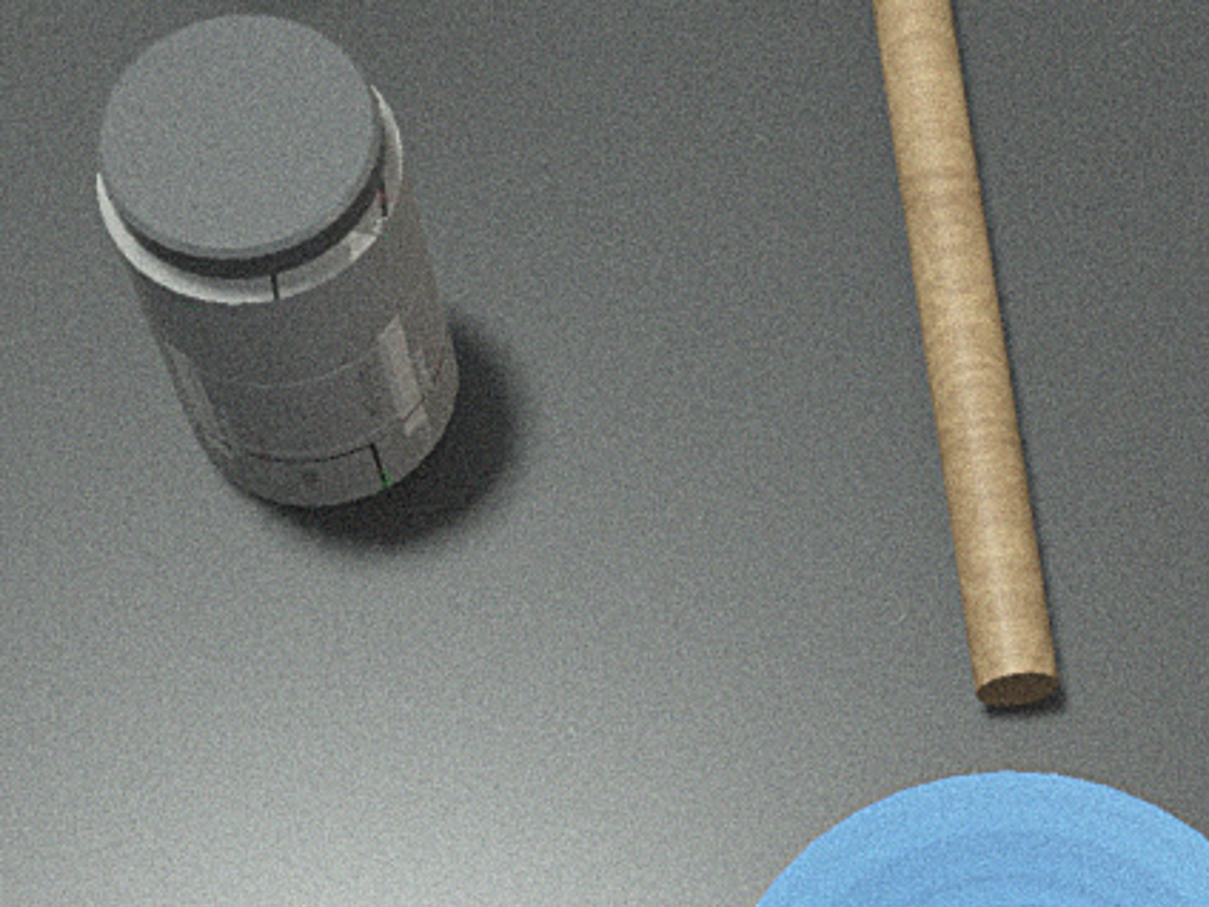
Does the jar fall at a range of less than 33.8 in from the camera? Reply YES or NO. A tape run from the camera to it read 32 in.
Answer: YES
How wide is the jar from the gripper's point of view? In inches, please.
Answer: ~2.9 in
